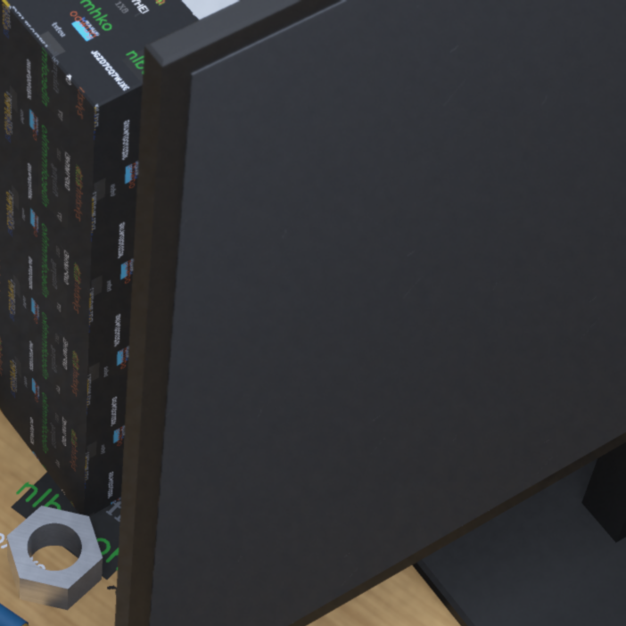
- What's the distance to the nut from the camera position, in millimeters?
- about 1103 mm
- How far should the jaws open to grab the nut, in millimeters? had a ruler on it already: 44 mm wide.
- 44 mm
